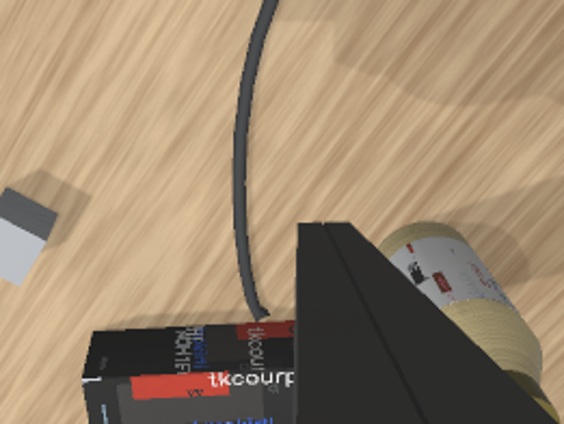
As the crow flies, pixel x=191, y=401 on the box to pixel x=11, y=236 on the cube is 4.3 inches.
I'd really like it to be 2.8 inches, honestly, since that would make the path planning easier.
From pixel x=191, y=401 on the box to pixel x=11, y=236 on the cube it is 4.3 inches.
